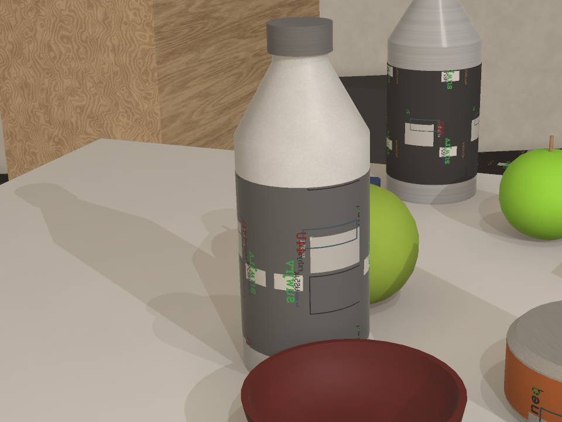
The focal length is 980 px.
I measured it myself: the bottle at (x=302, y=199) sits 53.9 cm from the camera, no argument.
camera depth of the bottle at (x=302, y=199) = 53.9 cm.
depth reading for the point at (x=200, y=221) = 85.5 cm.
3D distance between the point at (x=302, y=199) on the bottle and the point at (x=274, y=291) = 5.9 cm.
